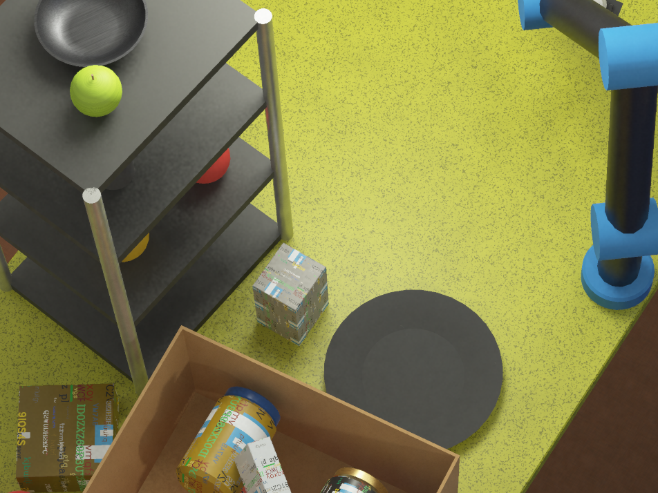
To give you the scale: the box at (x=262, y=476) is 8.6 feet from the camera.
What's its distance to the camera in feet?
8.6

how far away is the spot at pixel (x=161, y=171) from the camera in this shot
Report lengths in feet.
8.6

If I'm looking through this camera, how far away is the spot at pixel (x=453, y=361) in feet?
9.5

